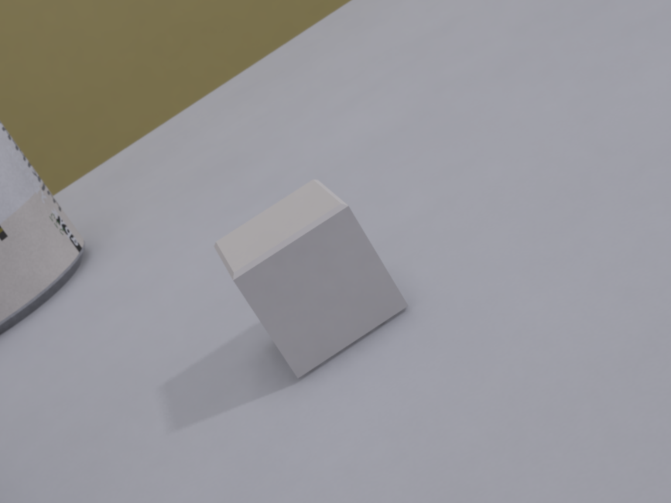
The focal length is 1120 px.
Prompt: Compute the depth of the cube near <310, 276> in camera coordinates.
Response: Roughly 23.3 centimetres

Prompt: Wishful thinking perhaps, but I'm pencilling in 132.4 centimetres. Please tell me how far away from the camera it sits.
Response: Roughly 23.3 centimetres

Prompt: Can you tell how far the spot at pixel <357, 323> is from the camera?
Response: Roughly 23.9 centimetres

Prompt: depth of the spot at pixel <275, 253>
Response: Roughly 23 centimetres

